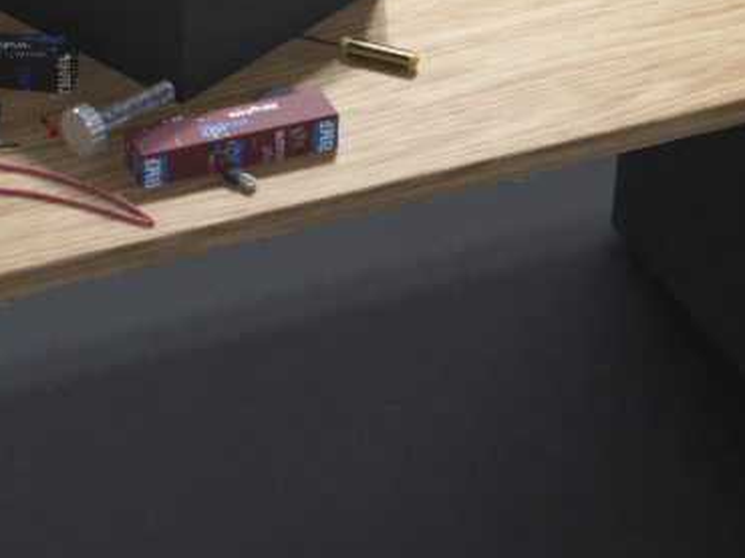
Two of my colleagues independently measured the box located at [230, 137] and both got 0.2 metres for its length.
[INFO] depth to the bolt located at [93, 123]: 2.7 metres
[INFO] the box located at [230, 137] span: 0.2 metres
